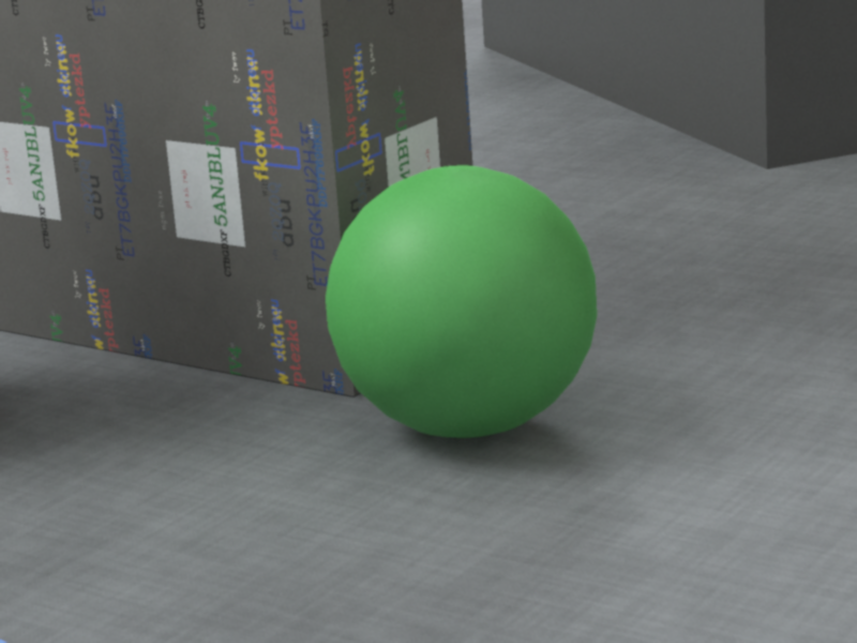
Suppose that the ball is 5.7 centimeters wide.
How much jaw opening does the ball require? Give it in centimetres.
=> 5.7 centimeters.
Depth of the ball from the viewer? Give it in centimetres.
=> 42.8 centimeters.
